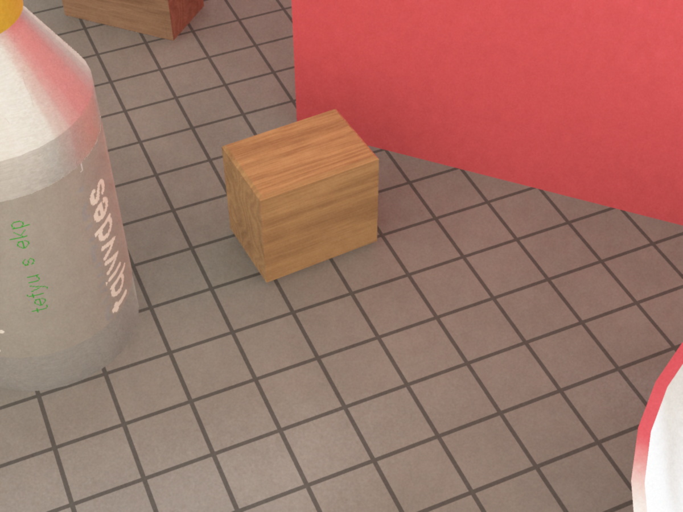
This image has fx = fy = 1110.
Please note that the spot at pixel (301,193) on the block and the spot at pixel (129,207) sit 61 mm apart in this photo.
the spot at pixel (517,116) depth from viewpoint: 296 mm
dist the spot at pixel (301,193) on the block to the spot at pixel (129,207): 61 mm
